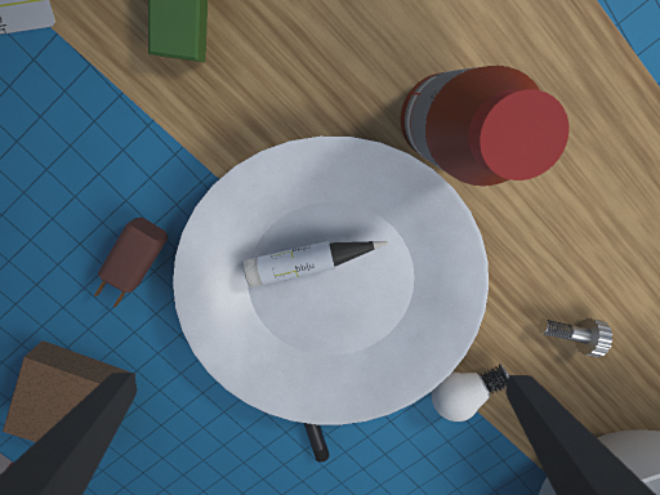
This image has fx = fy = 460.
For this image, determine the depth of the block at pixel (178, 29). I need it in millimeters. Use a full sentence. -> The z-distance from the camera to the block at pixel (178, 29) is 225 mm.
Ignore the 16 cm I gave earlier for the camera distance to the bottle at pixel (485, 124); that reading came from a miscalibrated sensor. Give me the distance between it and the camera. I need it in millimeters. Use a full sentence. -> Measured from the camera, the bottle at pixel (485, 124) is 152 mm away.
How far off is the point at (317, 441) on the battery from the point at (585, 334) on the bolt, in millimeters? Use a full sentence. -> From the point at (585, 334) on the bolt to the point at (317, 441) on the battery it is 191 mm.
